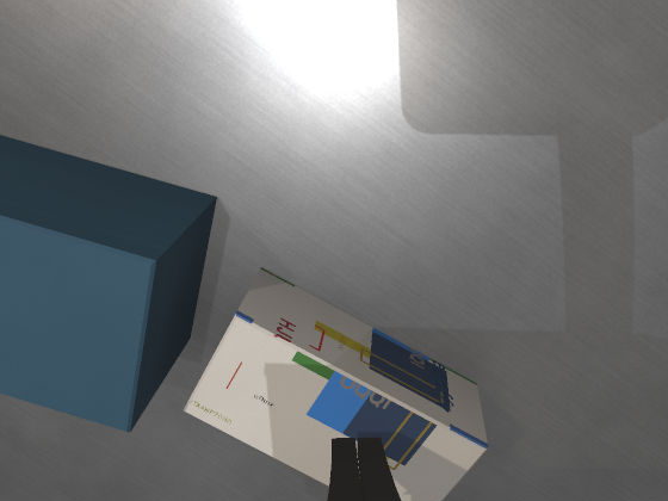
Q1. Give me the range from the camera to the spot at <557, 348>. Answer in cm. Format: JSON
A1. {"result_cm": 19}

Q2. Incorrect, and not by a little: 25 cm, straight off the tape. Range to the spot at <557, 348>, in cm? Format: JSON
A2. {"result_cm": 25}

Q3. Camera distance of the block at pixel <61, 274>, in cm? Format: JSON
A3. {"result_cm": 19}

